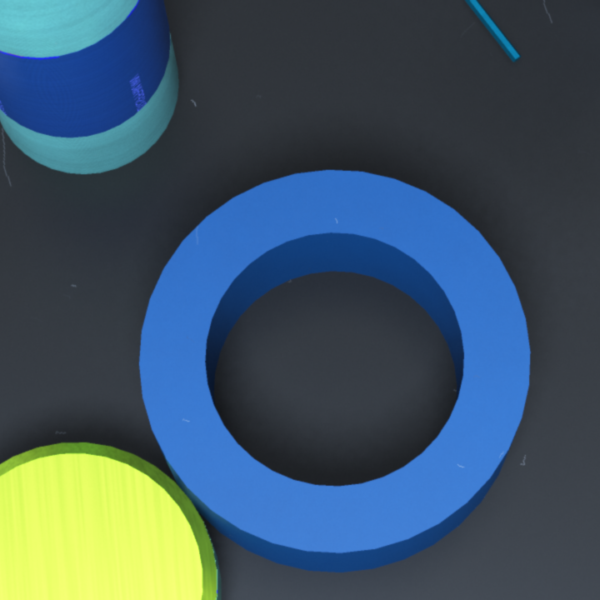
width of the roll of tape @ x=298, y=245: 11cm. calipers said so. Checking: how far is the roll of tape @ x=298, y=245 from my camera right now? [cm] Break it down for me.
True size ≈ 11.0 cm (your figure)
Edges: (164, 455), (512, 281)
Apparent size = √((512 - 164)² + (455 - 281)²) = 389 px
Focal length ≈ 2440 px
Depth = focal length × true size / apparent size = 2440 × 11.0 / 389 = 69.0 cm
